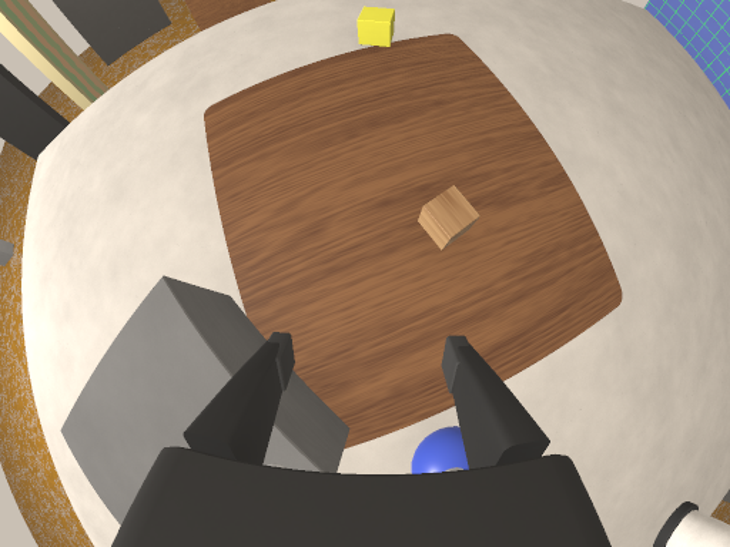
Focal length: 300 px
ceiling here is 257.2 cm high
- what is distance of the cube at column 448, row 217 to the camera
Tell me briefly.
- Depth: 19.9 cm.
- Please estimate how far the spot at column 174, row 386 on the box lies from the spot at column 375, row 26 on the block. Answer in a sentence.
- It's about 36.6 cm.
